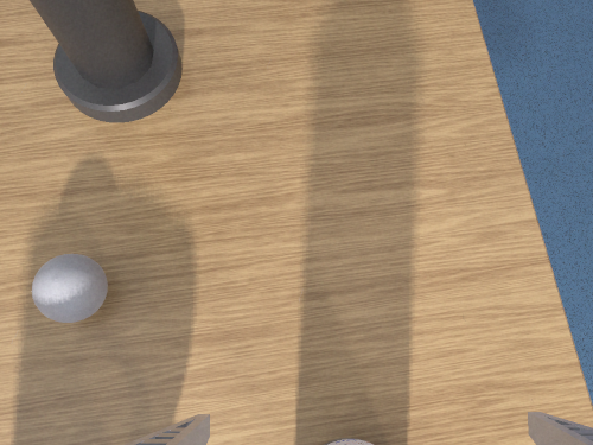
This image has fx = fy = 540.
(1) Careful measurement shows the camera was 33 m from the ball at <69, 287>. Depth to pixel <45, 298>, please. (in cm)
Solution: ~33 centimetres
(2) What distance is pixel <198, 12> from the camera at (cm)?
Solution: ~44 centimetres
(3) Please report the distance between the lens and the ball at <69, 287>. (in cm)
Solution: I think there's been a mix-up: it looks like 33 centimetres, not 33 m.
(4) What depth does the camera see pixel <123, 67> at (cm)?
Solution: ~38 centimetres
